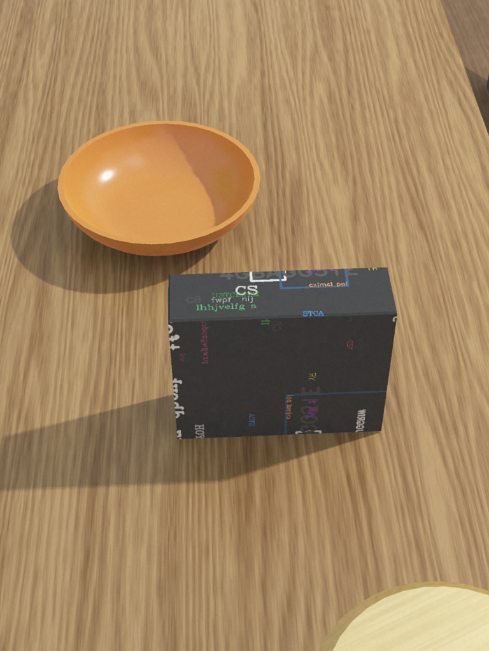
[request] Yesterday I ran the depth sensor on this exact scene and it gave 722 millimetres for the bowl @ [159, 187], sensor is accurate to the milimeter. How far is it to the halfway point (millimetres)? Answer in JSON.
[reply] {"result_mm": 361}
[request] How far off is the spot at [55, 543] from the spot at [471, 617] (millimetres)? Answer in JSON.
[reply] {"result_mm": 248}
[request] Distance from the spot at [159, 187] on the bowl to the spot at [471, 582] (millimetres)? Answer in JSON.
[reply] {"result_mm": 350}
